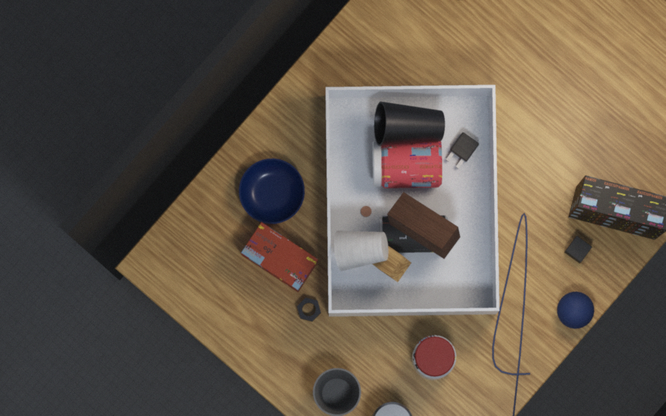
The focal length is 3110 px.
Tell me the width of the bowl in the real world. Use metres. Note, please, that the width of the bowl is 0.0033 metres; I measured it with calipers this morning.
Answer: It looks closer to 0.12 metres, so I'd double-check that 0.0033 metres.
